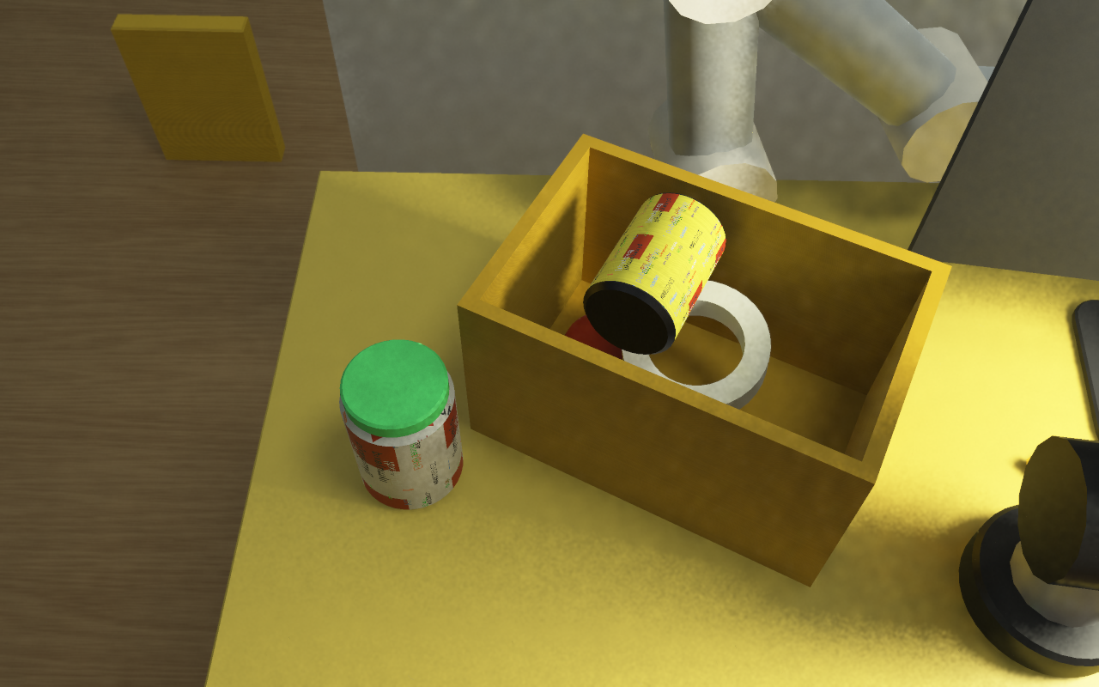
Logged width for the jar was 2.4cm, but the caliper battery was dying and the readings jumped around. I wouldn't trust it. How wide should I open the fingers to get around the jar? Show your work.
Depth ≈ 68.0 cm
Edges: (348, 433), (456, 415)
Size in pixels = √((456 − 348)² + (433 − 415)²) = 109 px
Focal length ≈ 940 px
Physical size = depth × size in pixels ÷ focal length = 68.0 × 109 ÷ 940 = 7.9 cm
